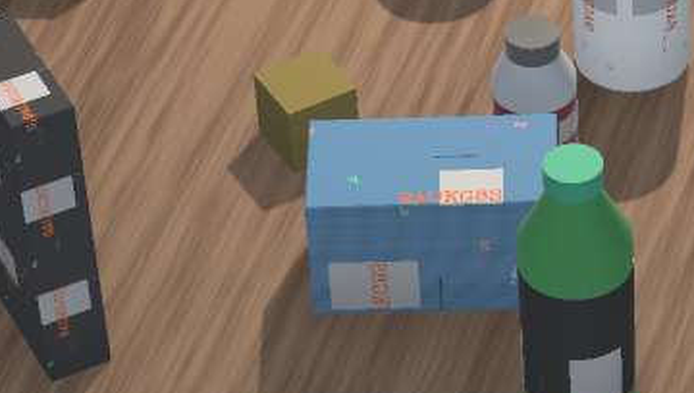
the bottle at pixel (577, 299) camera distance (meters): 1.8
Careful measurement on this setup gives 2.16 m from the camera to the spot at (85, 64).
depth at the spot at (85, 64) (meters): 2.16
